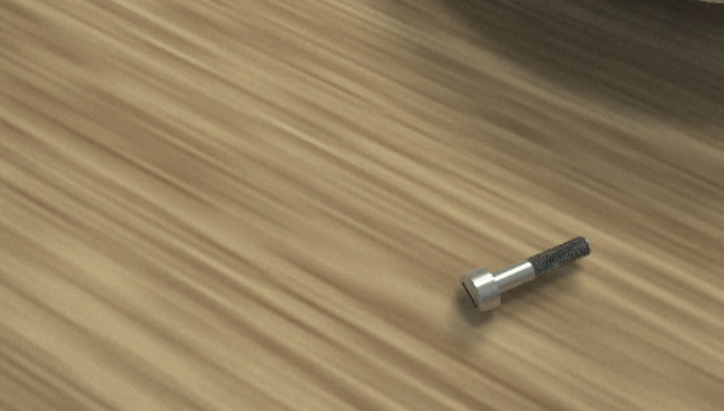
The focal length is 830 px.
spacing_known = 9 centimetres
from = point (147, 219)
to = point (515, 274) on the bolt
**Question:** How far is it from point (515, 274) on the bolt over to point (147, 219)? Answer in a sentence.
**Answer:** In the real scene, point (515, 274) on the bolt and point (147, 219) are separated by 9 centimetres, point to point.

